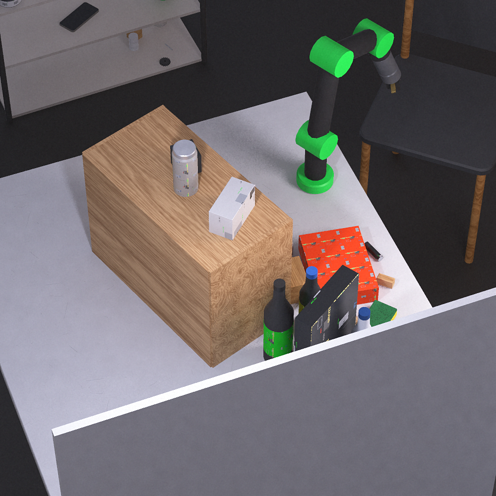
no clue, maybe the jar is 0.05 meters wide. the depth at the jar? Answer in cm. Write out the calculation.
Physical size ≈ 6.1 cm
Opposite edges: (172, 168), (197, 167)
Size in the image = √((197 - 172)² + (168 - 167)²) = 25 px
Focal length ≈ 1810 px
Depth = focal length · physical size / size in the image = 1810 · 6.1 / 25 = 441.6 cm
